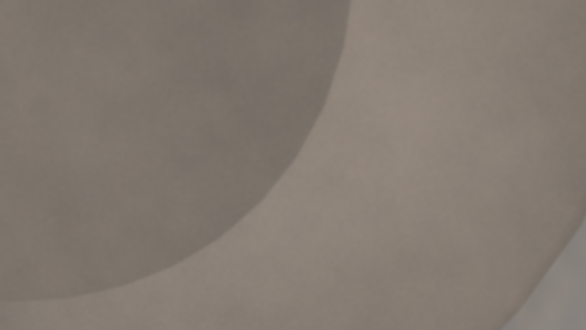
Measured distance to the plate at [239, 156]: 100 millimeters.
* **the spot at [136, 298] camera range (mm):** 108
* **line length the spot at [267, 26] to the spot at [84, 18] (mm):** 25
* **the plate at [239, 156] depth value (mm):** 100
